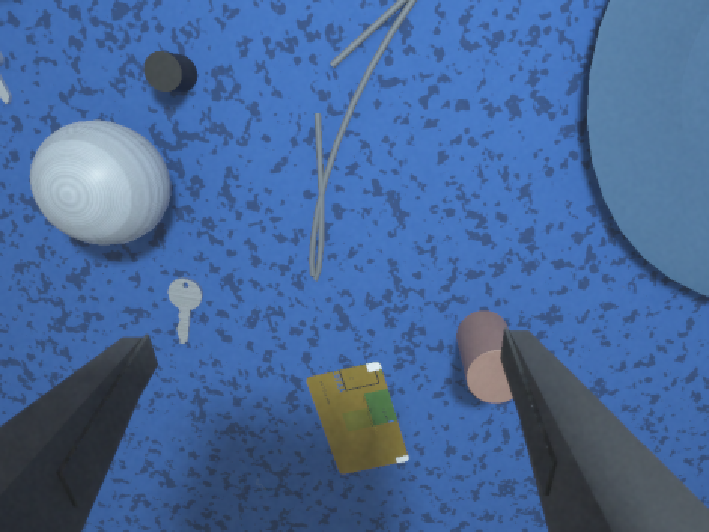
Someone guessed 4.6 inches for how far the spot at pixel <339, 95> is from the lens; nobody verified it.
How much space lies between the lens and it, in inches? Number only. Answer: 11.8
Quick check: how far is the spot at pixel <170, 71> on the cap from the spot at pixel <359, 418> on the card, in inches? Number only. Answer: 9.8
